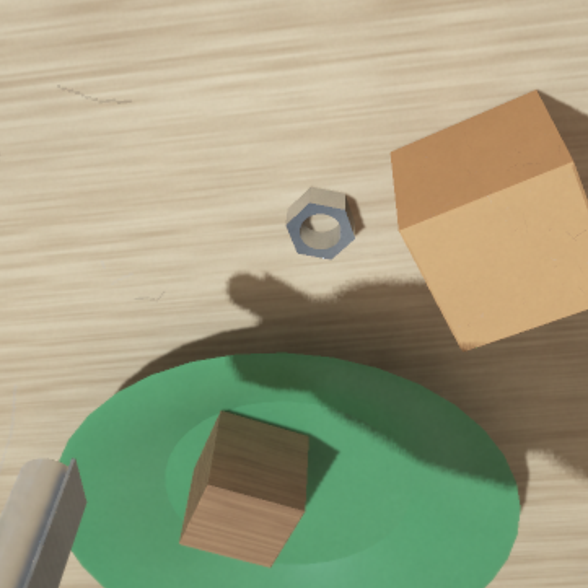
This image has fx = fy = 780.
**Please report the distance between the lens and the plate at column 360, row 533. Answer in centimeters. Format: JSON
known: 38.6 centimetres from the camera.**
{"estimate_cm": 38.6}

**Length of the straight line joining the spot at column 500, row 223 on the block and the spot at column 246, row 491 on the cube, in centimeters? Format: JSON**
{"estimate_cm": 15.2}

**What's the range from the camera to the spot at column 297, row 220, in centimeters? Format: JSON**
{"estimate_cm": 27.2}

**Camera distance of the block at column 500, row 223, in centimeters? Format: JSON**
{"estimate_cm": 22.1}

